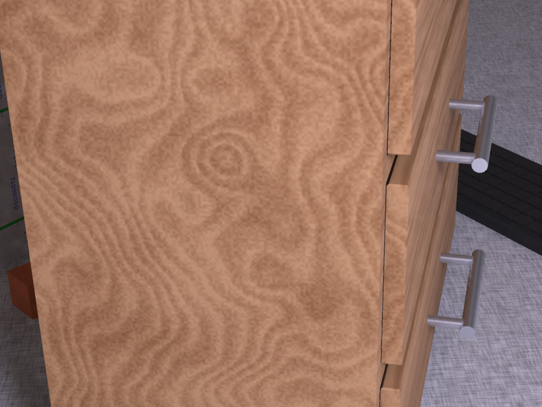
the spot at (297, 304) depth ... 0.61 metres
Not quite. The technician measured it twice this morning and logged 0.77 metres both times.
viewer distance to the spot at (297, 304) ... 0.77 metres
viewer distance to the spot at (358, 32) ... 0.67 metres
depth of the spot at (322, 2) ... 0.67 metres
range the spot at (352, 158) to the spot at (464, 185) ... 0.75 metres
